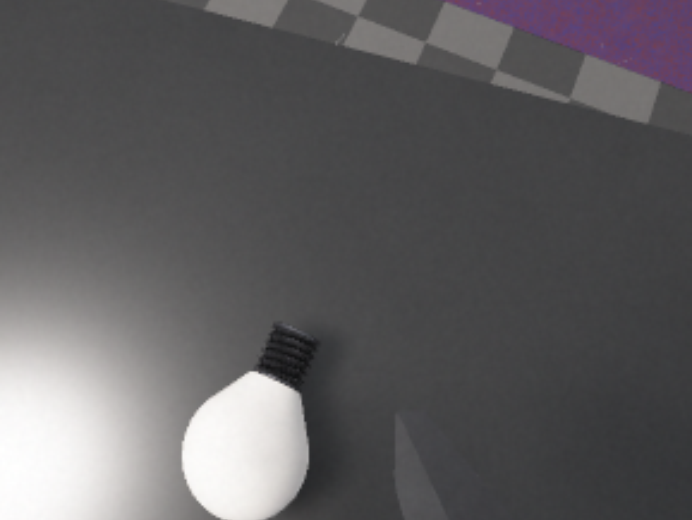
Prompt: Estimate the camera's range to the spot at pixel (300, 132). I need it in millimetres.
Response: 258 millimeters

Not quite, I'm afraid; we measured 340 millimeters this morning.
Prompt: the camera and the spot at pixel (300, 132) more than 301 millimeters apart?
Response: yep

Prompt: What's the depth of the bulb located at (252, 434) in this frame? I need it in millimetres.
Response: 256 millimeters

